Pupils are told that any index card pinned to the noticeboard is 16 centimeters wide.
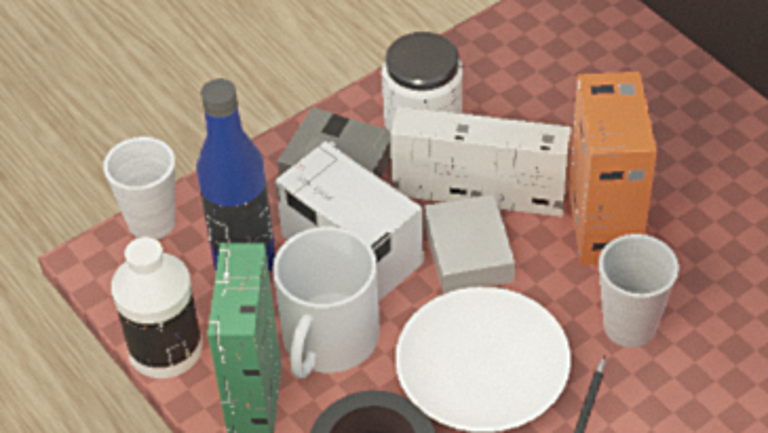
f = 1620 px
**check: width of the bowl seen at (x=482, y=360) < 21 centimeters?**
Yes

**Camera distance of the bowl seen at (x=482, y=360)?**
147 centimeters

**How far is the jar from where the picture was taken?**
158 centimeters

